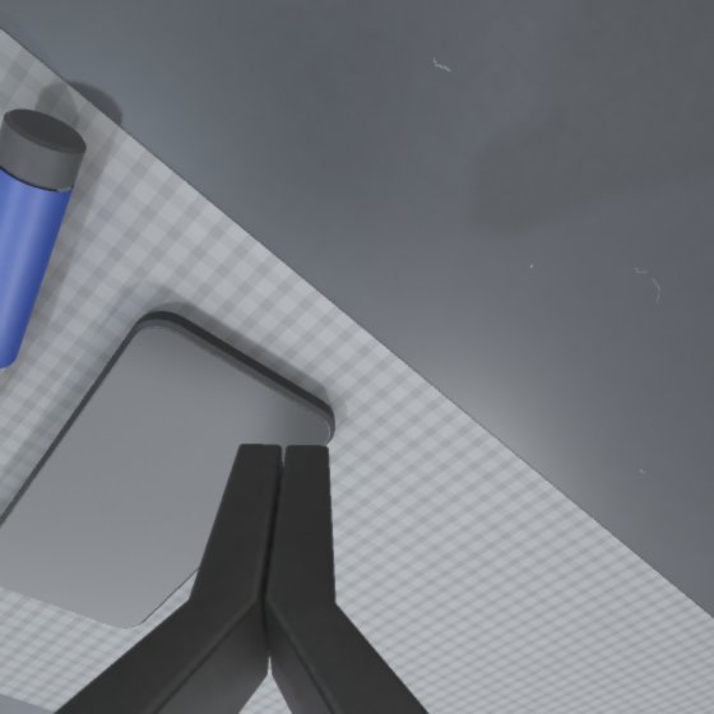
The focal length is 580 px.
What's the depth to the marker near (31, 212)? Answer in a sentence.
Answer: Relative to the camera, the marker near (31, 212) sits at a depth of 13.9 centimeters.
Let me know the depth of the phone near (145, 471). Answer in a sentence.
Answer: The distance from the camera to the phone near (145, 471) is 20 centimeters.
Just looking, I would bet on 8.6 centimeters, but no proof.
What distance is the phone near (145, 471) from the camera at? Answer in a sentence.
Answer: The scene depth at the phone near (145, 471) is 20 centimeters.
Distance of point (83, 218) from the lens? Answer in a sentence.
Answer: The distance from the camera to point (83, 218) is 15.7 centimeters.
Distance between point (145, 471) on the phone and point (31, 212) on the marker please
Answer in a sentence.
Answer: A straight line from point (145, 471) on the phone to point (31, 212) on the marker would be 9.6 centimeters long.
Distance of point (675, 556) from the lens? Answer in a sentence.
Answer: The z-distance from the camera to point (675, 556) is 25.2 centimeters.
